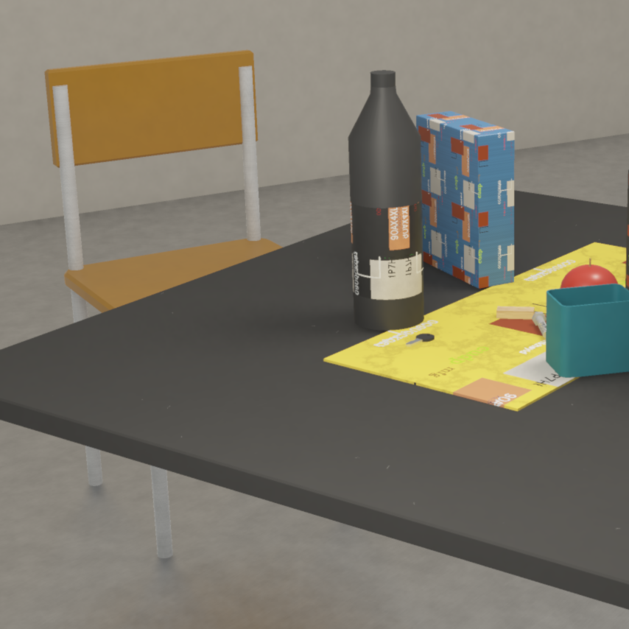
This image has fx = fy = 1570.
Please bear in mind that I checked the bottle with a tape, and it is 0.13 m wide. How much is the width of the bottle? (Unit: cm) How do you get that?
Physical span = 13.0 cm (as stated)
Answer: 13.0 cm
